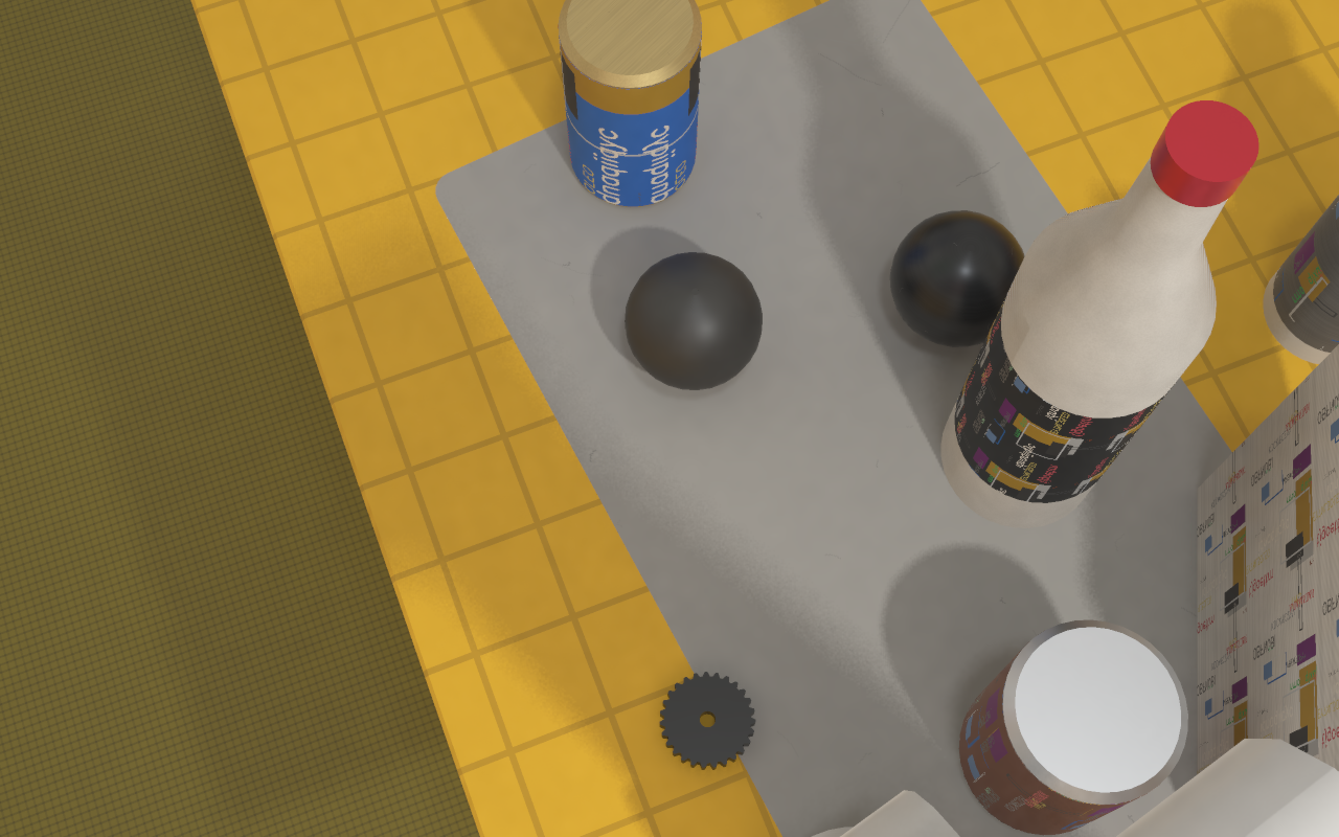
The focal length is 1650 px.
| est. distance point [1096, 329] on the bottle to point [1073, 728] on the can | 6.4 in. |
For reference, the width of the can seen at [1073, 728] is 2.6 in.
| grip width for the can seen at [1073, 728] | 2.6 in. |
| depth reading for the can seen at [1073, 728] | 24.2 in. |
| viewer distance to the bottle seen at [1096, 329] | 22.5 in. |
